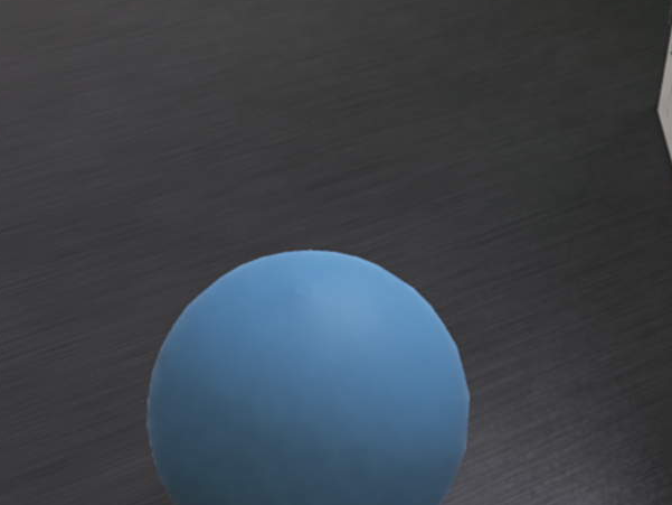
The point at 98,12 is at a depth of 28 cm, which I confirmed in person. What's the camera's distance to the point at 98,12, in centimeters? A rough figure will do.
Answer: 28 cm
